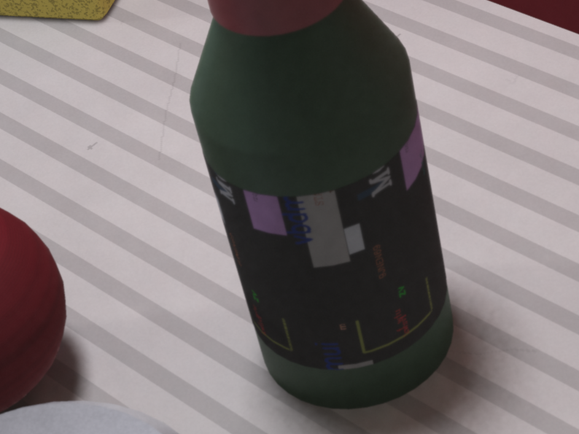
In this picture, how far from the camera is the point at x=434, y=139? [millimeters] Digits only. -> 463
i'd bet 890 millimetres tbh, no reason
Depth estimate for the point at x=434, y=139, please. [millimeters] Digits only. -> 463
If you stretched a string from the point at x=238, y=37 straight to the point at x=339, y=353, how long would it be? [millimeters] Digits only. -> 87
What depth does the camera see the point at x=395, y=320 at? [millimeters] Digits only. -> 379
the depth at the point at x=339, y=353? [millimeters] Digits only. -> 382
